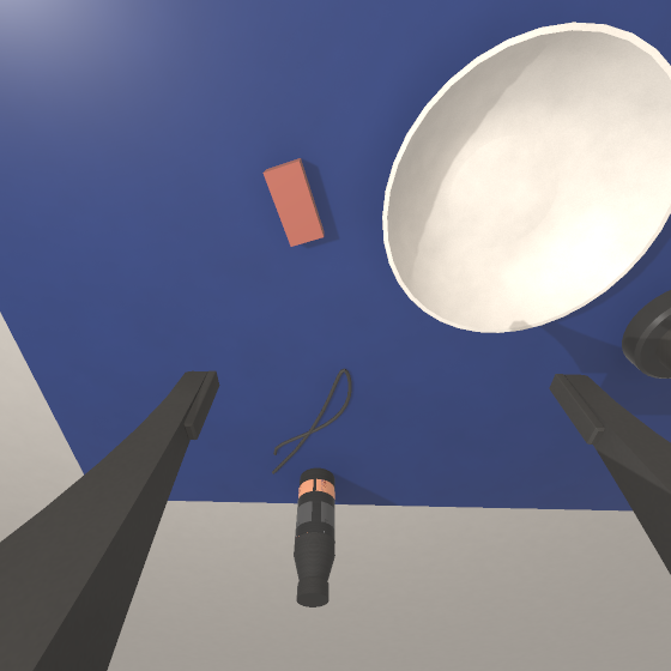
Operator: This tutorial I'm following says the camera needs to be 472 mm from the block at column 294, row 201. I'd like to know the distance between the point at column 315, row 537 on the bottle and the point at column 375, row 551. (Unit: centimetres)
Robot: approximately 185.4 centimetres
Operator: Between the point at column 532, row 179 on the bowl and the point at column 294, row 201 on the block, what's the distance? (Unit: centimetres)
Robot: approximately 16.7 centimetres
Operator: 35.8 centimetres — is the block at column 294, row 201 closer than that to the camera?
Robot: yes
